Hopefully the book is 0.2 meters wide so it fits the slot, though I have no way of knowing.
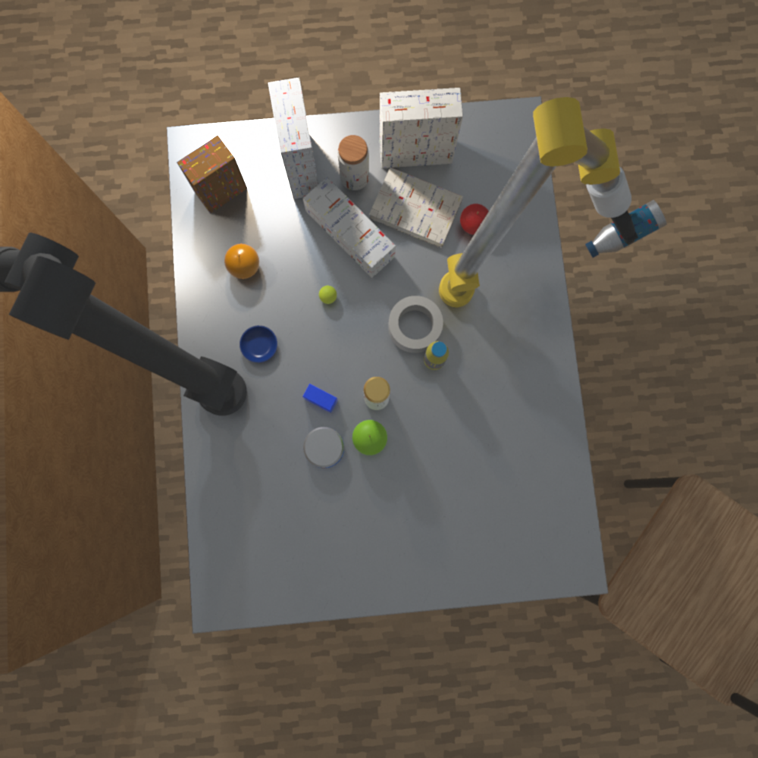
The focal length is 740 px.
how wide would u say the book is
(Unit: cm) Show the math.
Depth ≈ 162.8 cm
Opposite edges: (379, 192), (452, 222)
Span in pixels = √((452 − 379)² + (222 − 192)²) = 79 px
Physical span = depth × span in pixels / focal length = 162.8 × 79 / 740 = 17.4 cm
